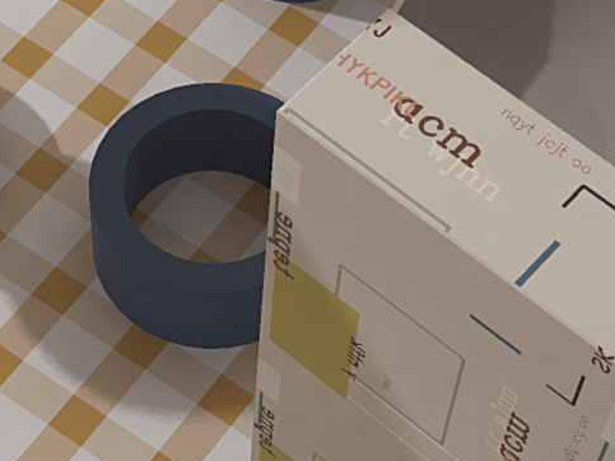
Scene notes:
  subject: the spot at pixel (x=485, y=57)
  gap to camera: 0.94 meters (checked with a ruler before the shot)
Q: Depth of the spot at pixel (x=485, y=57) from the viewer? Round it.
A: Using the given value, 0.94 meters.
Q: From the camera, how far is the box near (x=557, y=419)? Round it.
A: It's 0.59 meters away.
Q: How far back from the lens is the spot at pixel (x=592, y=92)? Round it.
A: 0.94 meters from the camera.
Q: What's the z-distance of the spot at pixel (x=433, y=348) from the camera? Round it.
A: The camera is 0.62 meters from the spot at pixel (x=433, y=348).
